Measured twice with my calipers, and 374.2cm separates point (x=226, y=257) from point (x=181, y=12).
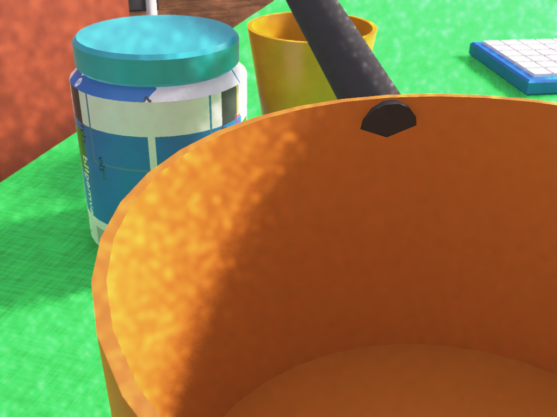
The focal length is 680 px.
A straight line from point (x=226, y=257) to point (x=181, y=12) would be 374.2cm long.
